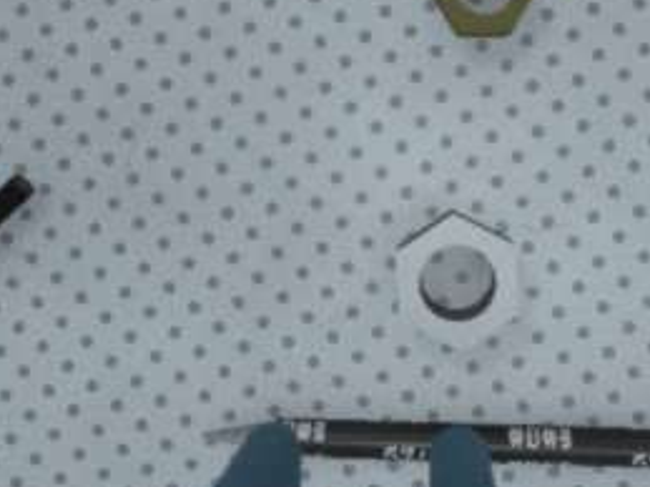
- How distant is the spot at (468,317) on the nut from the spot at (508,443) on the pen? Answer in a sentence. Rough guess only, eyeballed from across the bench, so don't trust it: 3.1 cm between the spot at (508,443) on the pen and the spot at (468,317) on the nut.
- The spot at (508,443) on the pen and the spot at (468,317) on the nut are 3.7 cm apart.
